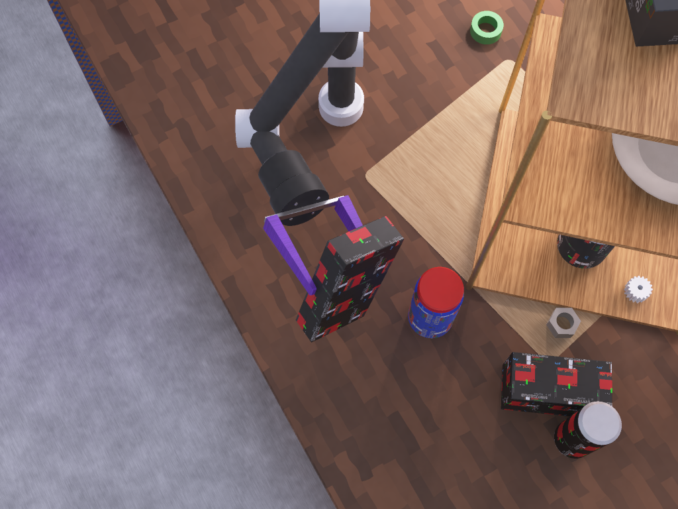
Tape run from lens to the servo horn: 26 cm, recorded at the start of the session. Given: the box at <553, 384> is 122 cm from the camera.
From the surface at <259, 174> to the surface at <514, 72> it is 43 cm.
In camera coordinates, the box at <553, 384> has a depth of 122 cm.
